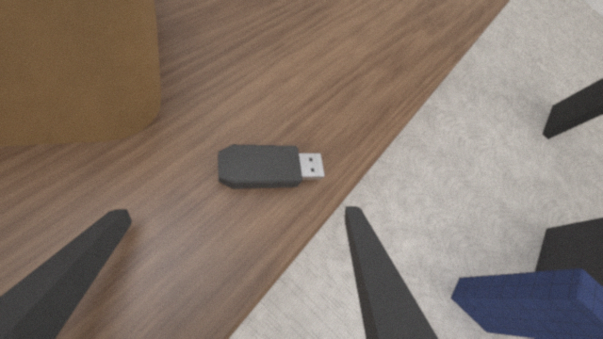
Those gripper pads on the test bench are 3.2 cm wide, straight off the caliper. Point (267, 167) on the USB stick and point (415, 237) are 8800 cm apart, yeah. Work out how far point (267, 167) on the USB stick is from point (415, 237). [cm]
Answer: It looks closer to 114.8 cm, so I'd double-check that 8800 cm.
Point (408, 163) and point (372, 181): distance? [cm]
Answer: 22.9 cm
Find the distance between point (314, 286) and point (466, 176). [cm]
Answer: 94.5 cm
